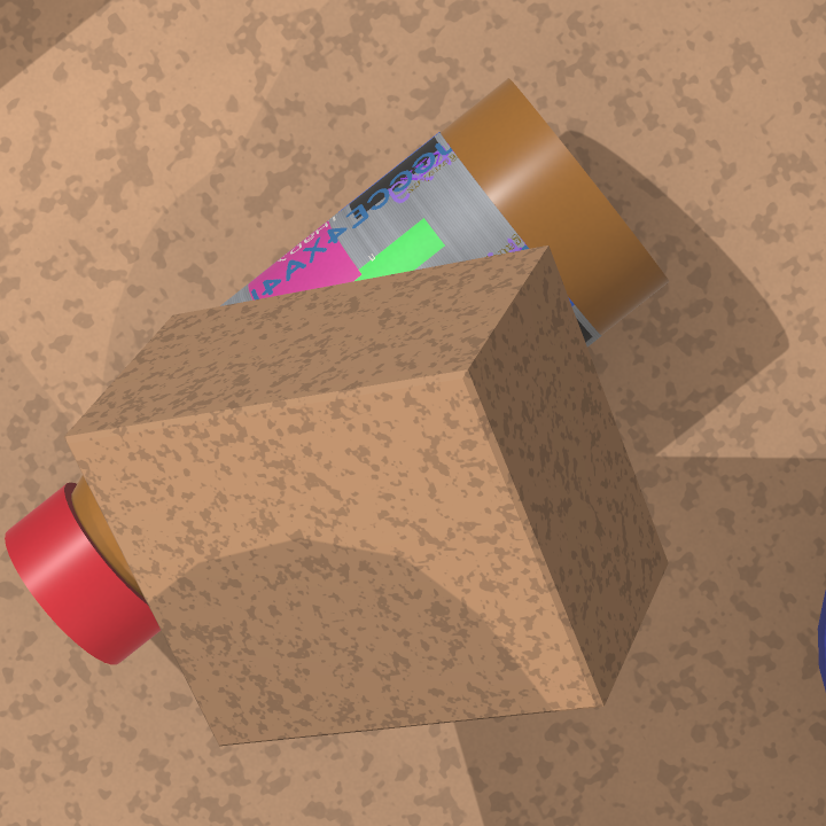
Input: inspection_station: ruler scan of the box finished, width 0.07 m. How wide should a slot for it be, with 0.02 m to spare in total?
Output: 0.09 m
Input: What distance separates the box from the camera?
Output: 0.3 m
